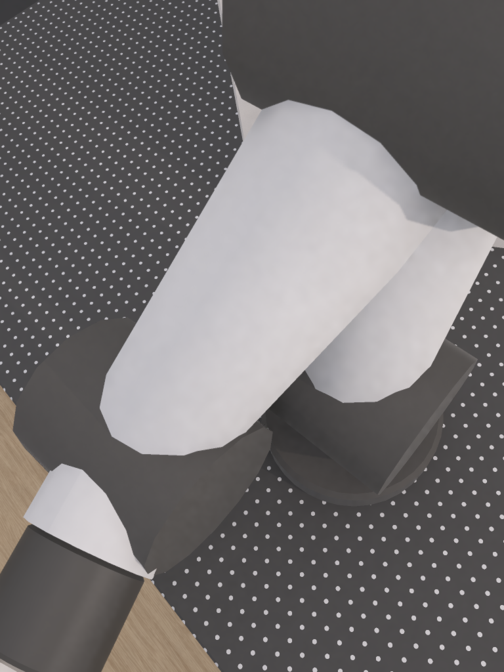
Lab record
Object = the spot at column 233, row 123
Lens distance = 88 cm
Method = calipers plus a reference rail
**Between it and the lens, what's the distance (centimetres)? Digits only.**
88

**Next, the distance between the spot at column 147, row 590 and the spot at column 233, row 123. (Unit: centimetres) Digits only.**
131

